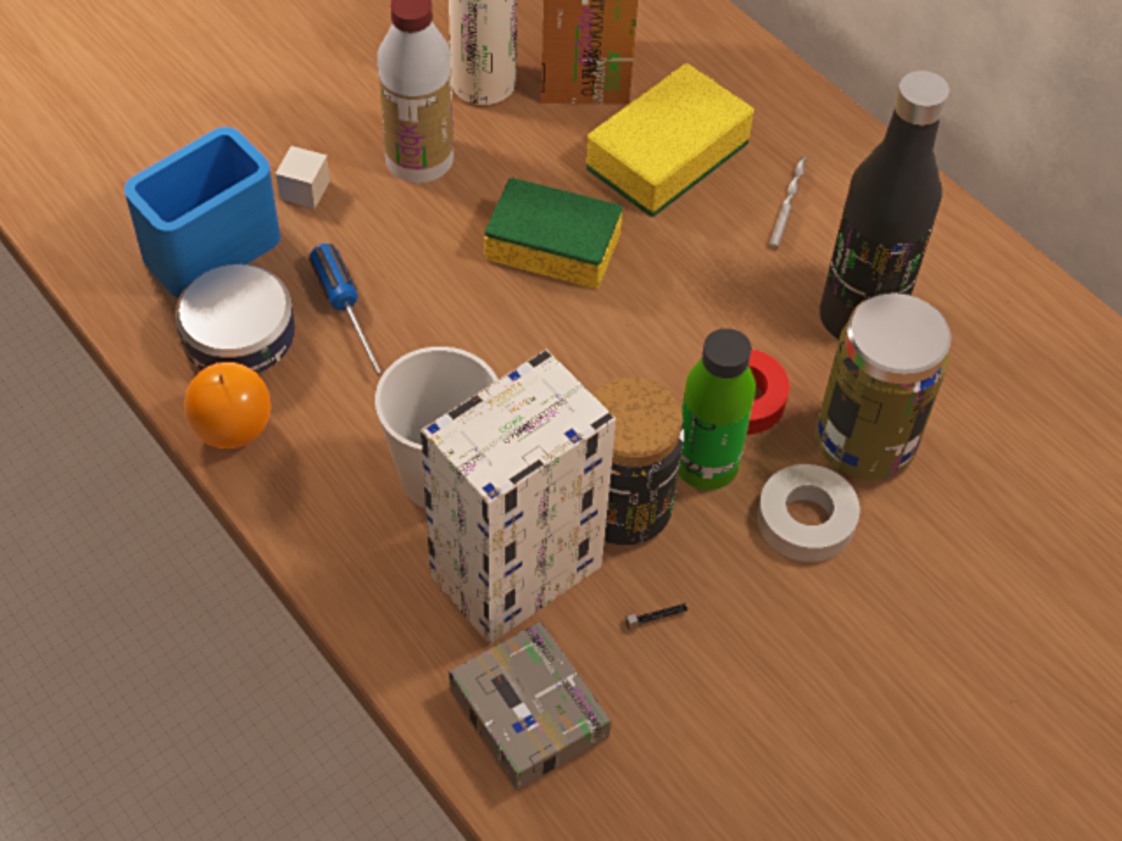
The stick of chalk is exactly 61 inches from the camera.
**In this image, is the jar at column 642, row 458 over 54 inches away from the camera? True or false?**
false

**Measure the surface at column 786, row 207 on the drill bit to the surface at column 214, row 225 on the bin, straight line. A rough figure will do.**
17 inches

